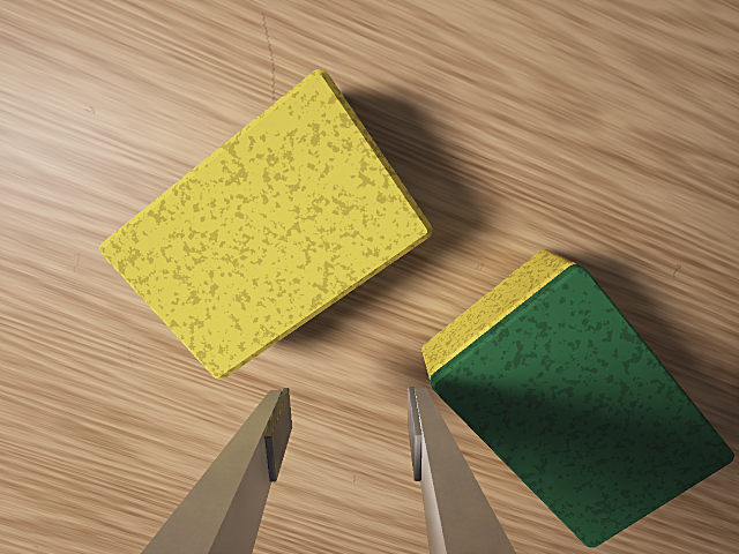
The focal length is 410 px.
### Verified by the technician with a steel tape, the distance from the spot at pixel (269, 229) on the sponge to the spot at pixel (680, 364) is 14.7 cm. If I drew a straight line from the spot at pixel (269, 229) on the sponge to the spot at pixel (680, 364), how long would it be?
14.7 cm

